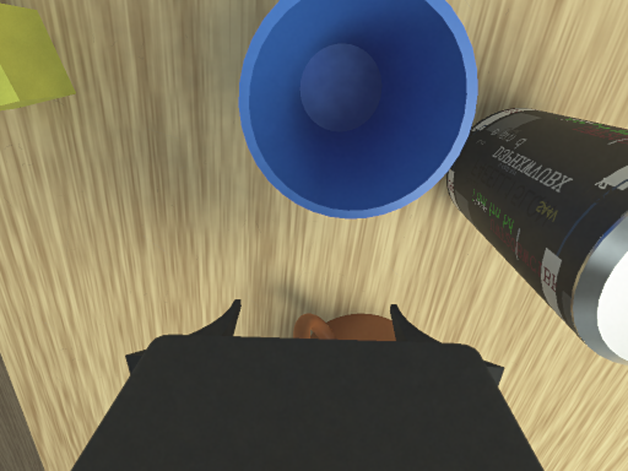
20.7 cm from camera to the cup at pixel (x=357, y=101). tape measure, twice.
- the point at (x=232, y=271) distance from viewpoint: 26.5 cm
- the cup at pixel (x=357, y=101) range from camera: 20.7 cm
